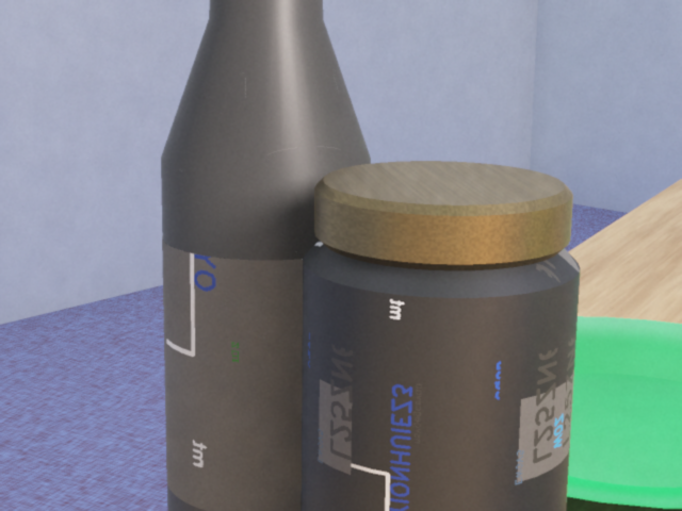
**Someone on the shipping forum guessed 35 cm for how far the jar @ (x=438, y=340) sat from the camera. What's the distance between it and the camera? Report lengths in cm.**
29.2 cm

